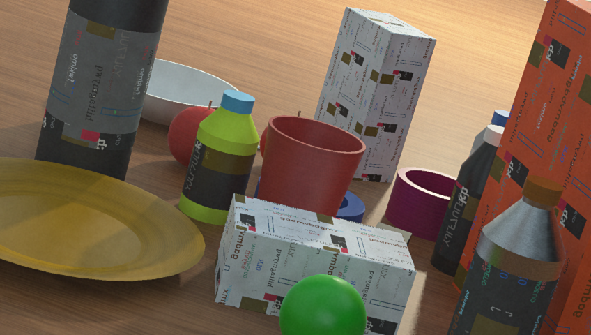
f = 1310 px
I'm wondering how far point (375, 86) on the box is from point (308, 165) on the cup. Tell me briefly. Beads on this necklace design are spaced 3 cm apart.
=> Point (308, 165) on the cup and point (375, 86) on the box are 31.2 cm apart.
